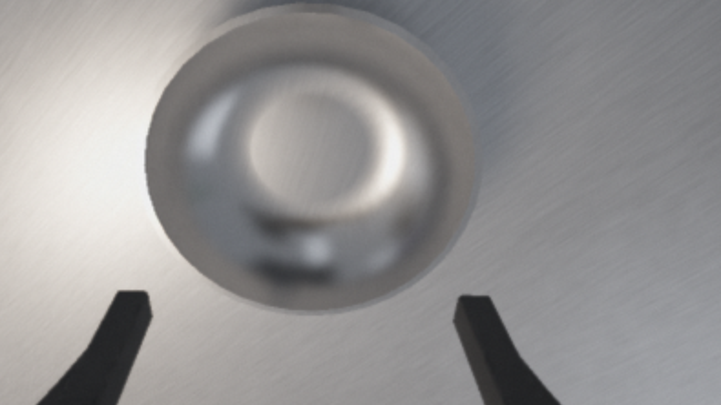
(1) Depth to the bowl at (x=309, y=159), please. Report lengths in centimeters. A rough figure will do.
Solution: 21
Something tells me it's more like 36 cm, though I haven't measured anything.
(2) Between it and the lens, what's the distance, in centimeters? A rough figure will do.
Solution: 21
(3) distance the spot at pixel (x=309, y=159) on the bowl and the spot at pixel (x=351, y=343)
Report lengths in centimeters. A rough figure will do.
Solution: 12
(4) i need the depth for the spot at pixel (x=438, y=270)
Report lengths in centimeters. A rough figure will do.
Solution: 26
